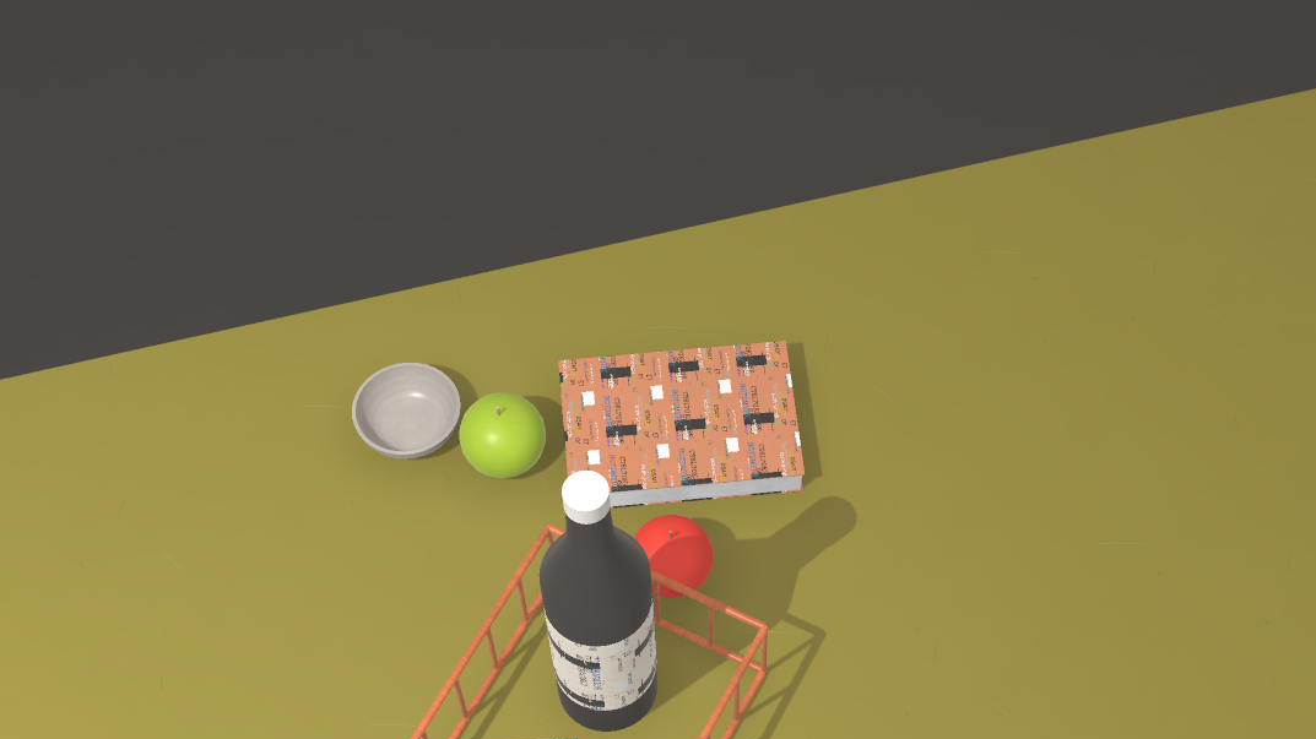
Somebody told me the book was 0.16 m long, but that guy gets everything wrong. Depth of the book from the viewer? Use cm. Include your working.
Actual size ≈ 18.5 cm
Edge pixels: (564, 436), (795, 416)
Apparent size = √((795 − 564)² + (436 − 416)²) = 232 px
Focal length ≈ 2100 px
Depth = focal length × actual size / apparent size = 2100 × 18.5 / 232 = 167.5 cm
